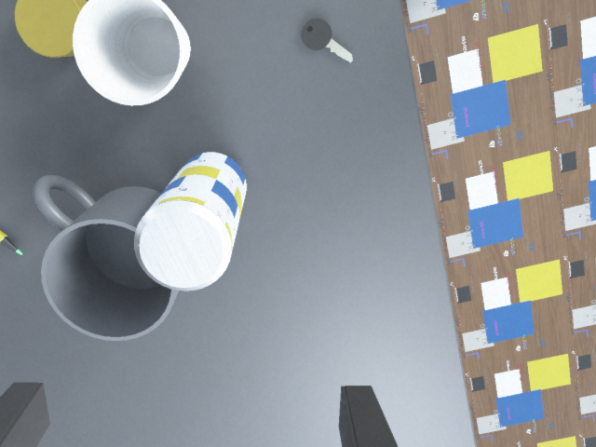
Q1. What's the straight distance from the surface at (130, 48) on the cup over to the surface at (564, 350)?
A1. 52.2 inches

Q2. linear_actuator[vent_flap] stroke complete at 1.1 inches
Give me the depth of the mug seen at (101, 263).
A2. 16.2 inches

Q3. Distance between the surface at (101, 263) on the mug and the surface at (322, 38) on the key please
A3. 9.7 inches

